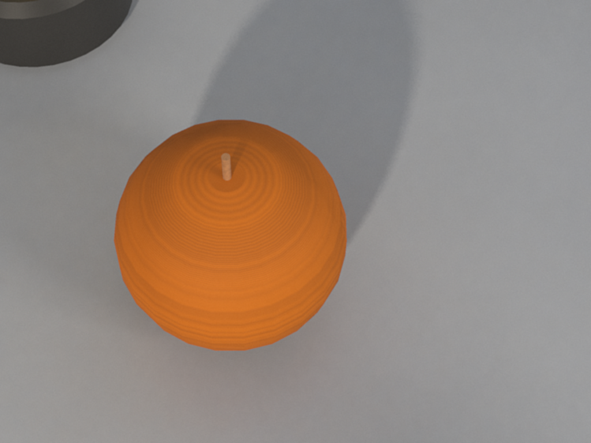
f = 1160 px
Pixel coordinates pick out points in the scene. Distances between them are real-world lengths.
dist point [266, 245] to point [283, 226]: 0.3 inches
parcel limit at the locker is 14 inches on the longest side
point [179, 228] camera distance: 12.9 inches
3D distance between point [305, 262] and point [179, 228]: 1.5 inches
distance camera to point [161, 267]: 13 inches
